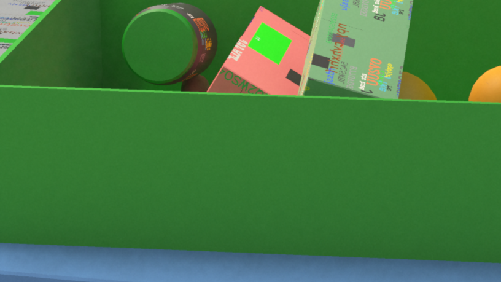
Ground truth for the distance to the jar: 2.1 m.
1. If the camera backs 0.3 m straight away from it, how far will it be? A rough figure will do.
2.4 m
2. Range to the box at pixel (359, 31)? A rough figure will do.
1.9 m
